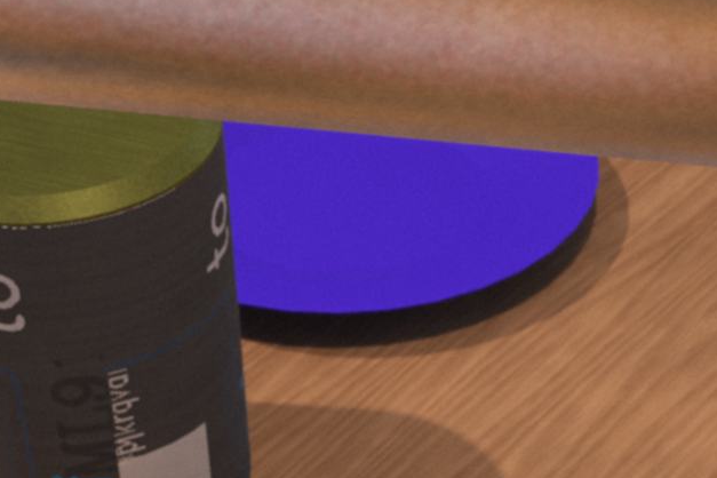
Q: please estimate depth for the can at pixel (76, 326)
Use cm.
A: ~35.5 centimetres
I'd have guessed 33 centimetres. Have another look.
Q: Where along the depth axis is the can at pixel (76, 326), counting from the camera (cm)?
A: ~35.5 centimetres
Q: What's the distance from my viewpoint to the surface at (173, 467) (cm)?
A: ~38.6 centimetres
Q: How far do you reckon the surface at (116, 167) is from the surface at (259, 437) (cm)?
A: ~11.9 centimetres
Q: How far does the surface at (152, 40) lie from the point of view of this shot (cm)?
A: ~16.4 centimetres
